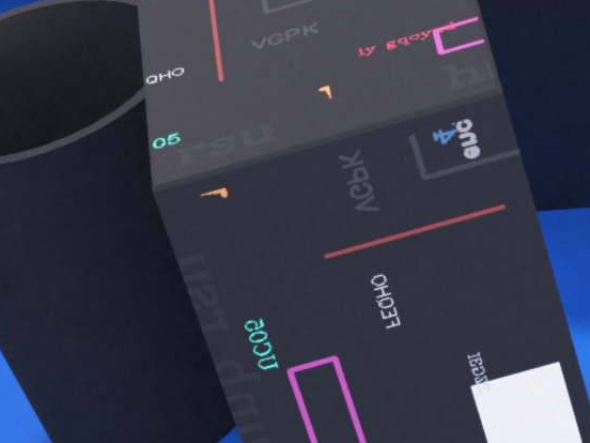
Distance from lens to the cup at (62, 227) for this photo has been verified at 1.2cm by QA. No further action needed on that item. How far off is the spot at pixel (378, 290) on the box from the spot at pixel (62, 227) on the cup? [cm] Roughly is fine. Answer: About 10cm apart.
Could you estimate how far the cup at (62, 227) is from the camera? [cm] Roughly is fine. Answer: I think there's been a mix-up: it looks like 65cm, not 1.2cm.
